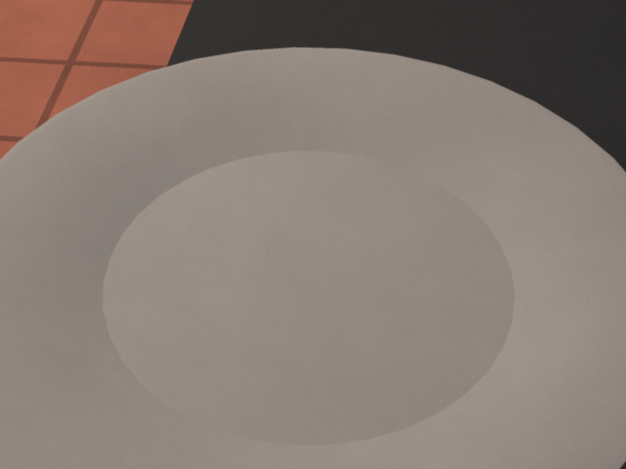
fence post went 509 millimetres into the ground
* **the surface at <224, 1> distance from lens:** 494 millimetres
